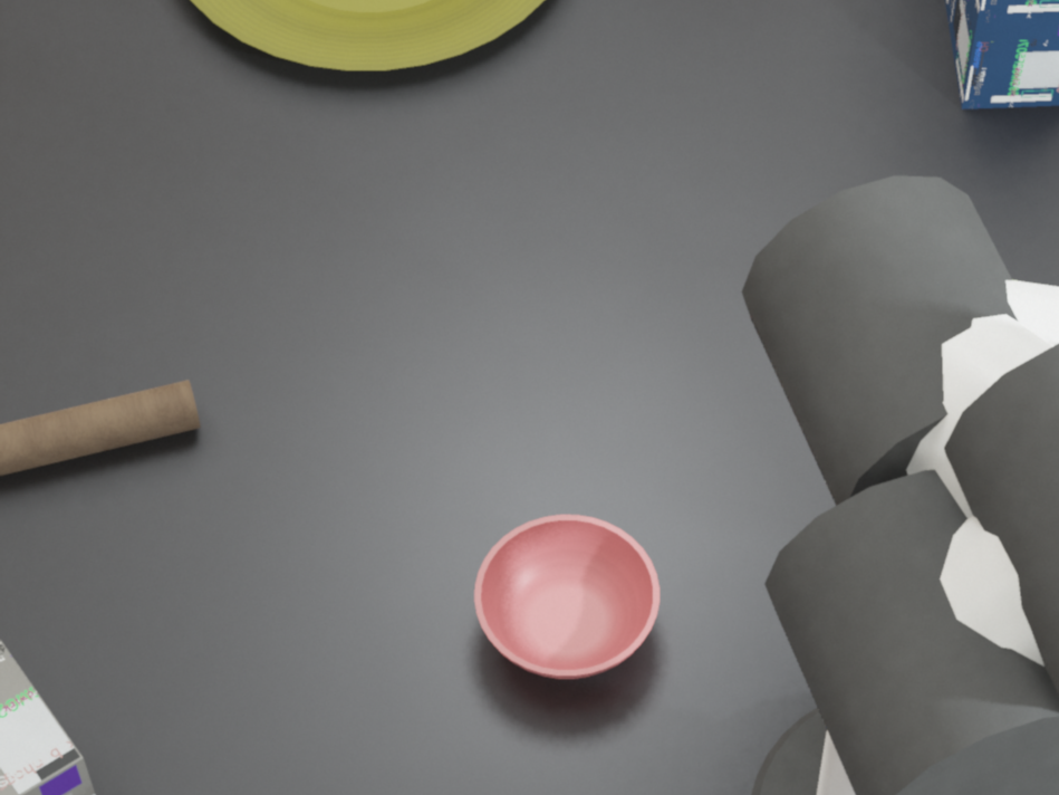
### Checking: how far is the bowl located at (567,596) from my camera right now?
1.41 metres

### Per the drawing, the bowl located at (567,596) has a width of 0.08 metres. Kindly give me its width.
0.08 metres

